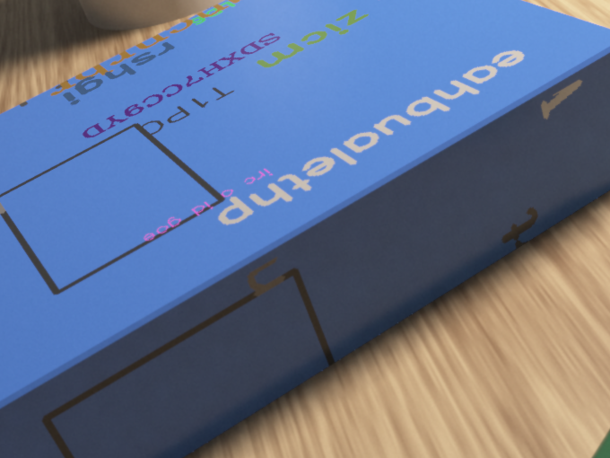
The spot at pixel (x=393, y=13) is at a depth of 10 inches.
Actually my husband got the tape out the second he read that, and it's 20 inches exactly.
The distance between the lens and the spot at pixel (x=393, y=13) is 20 inches.
